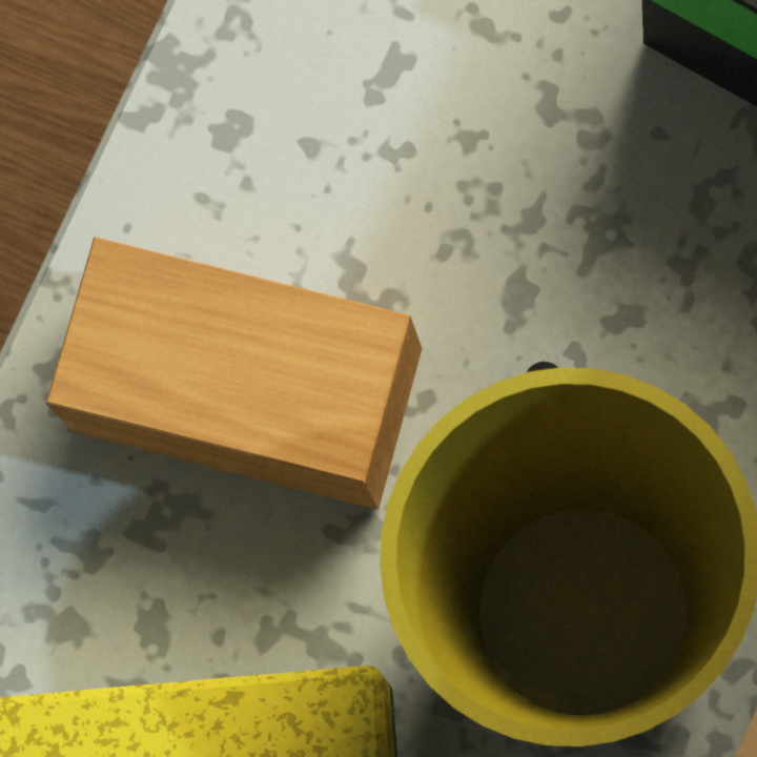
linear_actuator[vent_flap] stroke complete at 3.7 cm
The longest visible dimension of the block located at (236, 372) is 6.9 cm.
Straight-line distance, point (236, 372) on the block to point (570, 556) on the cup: 7.9 cm.
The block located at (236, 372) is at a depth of 71.1 cm.
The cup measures 6.8 cm across.
